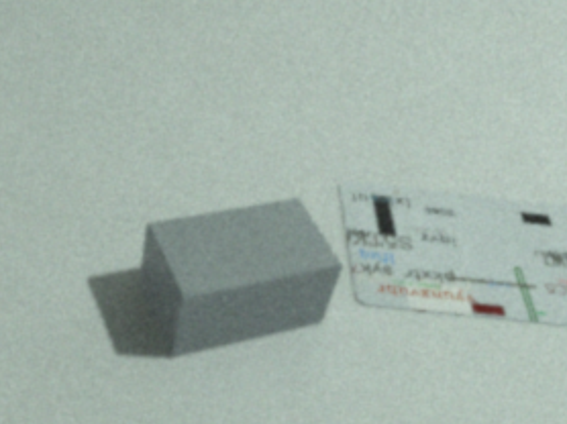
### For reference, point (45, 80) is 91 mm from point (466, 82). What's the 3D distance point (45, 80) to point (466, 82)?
91 mm

